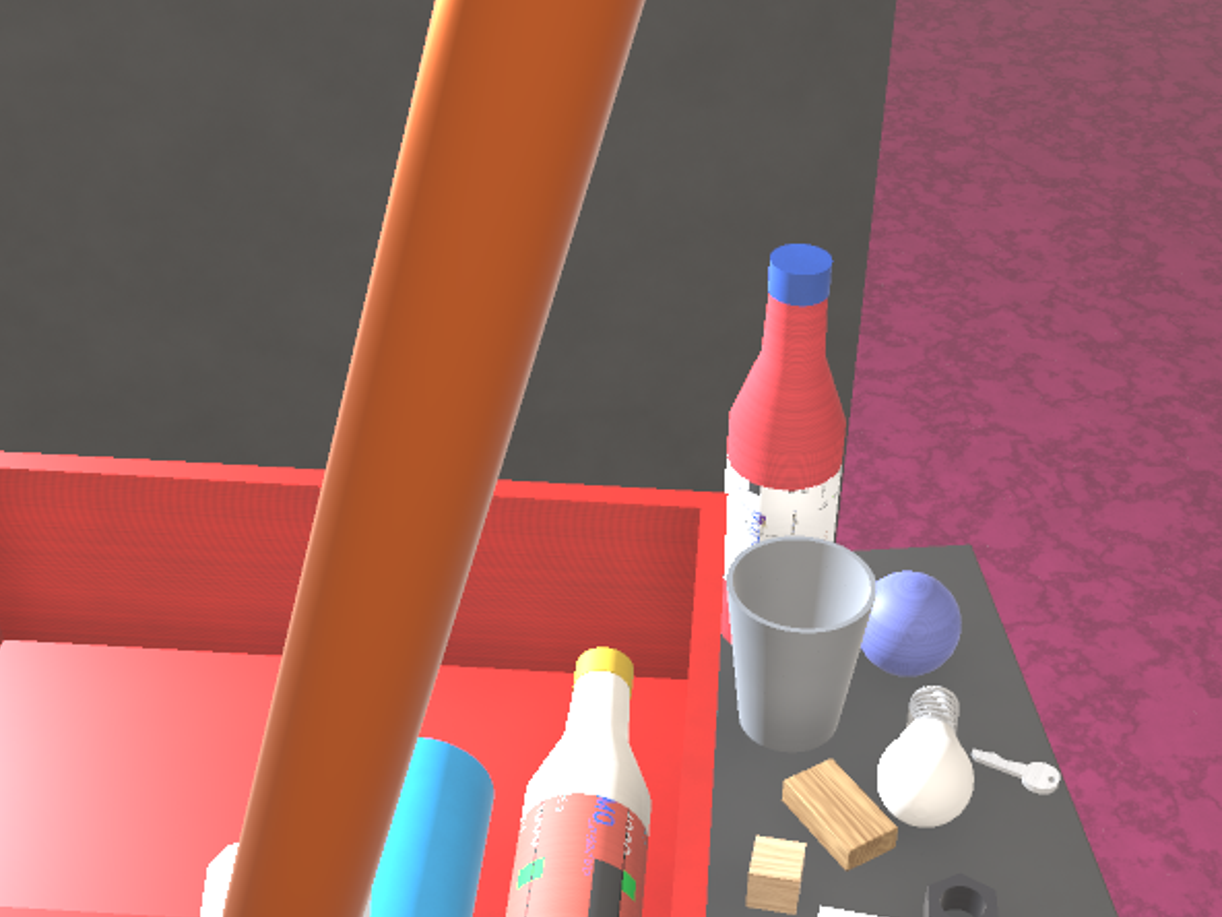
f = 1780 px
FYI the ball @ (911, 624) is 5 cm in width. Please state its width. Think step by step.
True span = 5.0 cm, as given
There's nothing to calculate: the width is 5.0 cm.
